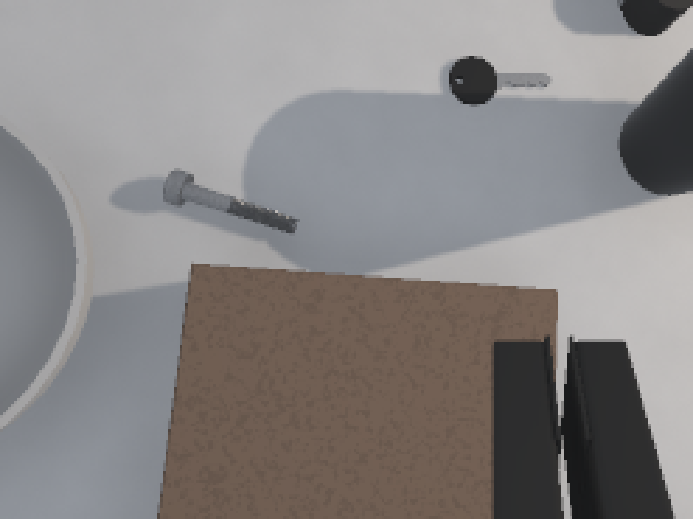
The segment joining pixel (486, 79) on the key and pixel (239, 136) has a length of 12.3 cm.
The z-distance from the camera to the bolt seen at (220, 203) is 28.5 cm.
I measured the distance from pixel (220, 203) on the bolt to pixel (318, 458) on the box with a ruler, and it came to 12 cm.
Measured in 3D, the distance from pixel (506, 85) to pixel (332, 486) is 20.9 cm.
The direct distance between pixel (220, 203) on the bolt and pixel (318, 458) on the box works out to 12 cm.
